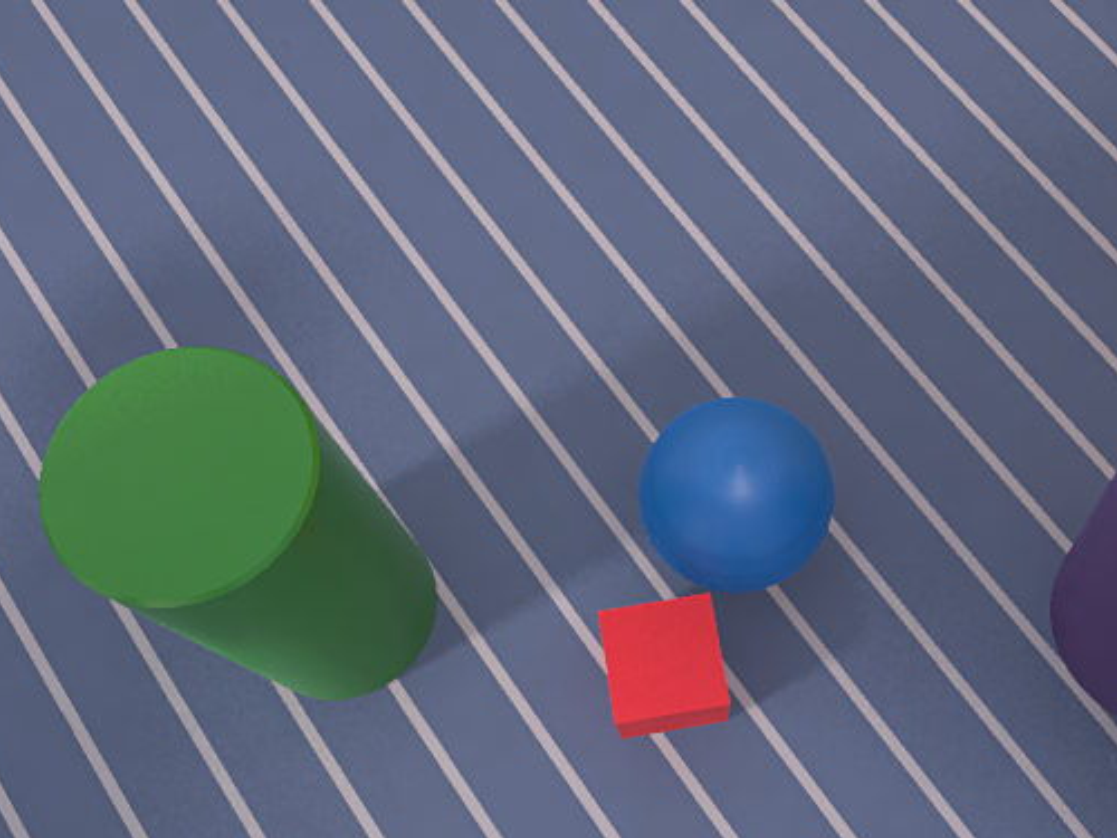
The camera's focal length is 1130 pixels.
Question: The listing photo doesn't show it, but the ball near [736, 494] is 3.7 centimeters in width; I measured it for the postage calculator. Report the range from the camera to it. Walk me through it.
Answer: True size ~ 3.7 cm, as given
Endpoints: (640, 496), (832, 496)
Size in pixels = 832 - 640 = 192 px
Depth = focal length * true size / size in pixels = 1130 * 3.7 / 192 = 21.8 cm
